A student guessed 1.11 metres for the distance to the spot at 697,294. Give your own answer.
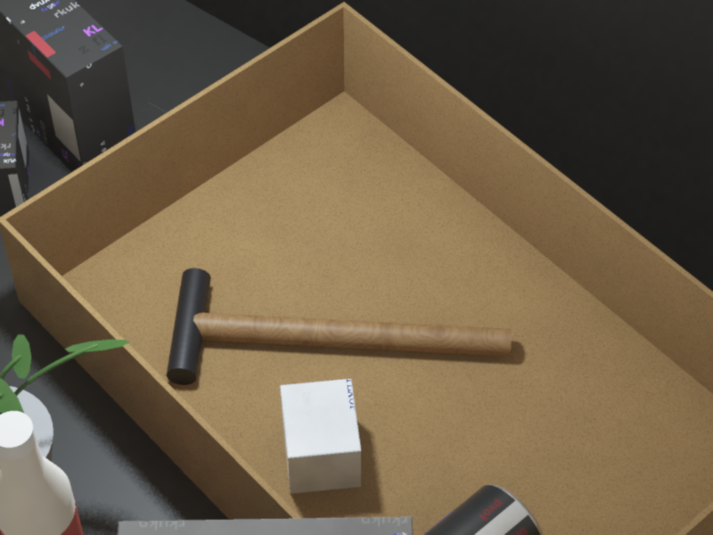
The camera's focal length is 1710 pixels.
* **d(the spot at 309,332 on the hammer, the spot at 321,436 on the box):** 0.14 metres.
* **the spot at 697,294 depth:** 1.44 metres.
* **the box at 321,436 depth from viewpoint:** 1.41 metres.
